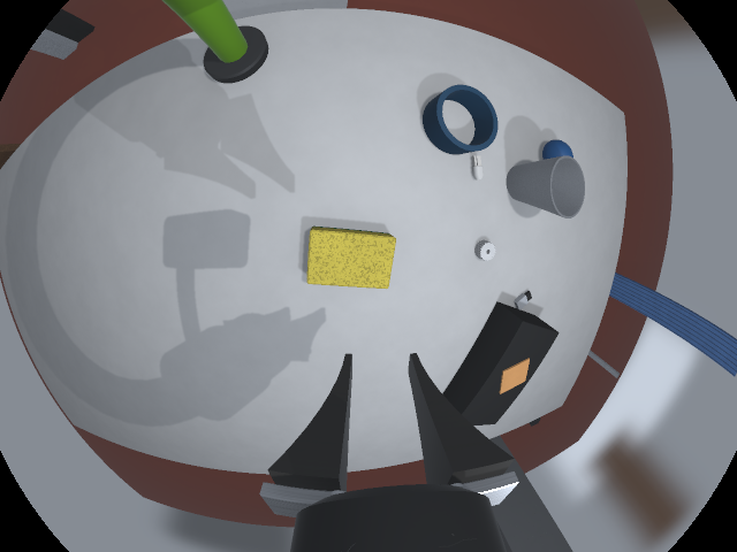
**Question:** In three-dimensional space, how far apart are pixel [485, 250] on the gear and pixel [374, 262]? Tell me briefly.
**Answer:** About 17.3 cm apart.

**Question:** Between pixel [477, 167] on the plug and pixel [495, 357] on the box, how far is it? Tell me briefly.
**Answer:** Roughly 29.9 cm in a straight line.

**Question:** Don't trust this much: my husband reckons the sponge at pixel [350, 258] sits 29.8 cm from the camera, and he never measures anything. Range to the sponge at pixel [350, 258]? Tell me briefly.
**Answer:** About 30.9 cm.

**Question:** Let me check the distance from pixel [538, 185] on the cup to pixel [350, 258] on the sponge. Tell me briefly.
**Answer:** ~26.3 cm

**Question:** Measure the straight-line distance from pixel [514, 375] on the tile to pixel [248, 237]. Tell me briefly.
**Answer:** It's about 48.2 cm.

